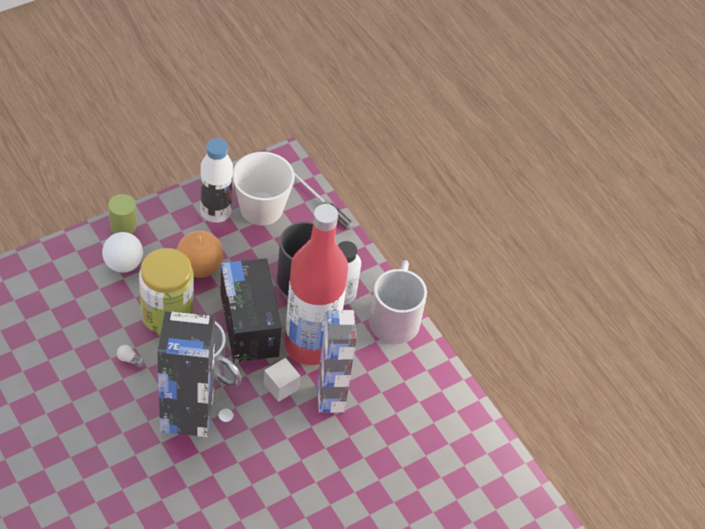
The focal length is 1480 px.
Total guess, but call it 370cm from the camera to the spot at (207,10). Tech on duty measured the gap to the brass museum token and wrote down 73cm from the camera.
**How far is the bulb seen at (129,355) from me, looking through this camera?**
around 206cm

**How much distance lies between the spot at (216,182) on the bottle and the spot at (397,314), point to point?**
around 33cm

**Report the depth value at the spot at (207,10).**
around 335cm

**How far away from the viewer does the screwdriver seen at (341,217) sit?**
around 225cm

